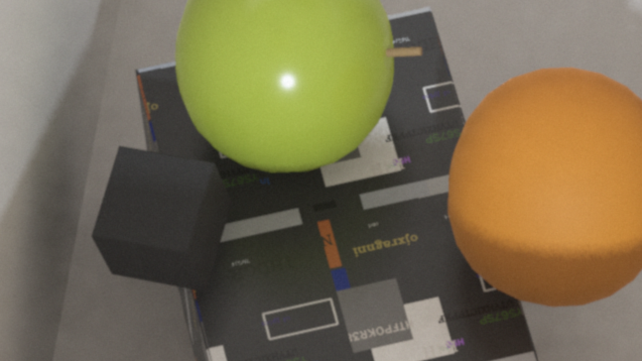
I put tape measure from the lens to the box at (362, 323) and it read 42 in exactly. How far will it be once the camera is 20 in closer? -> That would be 22 in.
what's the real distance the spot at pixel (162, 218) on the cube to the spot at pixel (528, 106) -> It comes to 4.2 in.
